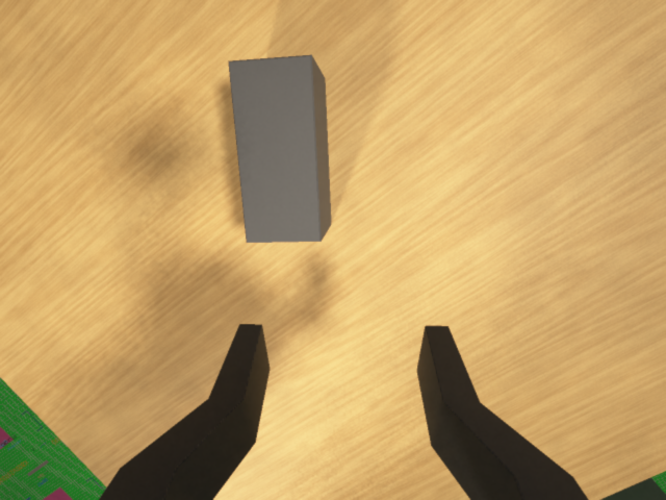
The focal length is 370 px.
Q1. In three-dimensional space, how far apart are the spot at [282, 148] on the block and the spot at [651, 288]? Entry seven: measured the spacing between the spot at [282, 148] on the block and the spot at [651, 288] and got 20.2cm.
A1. The answer is 20.2cm.

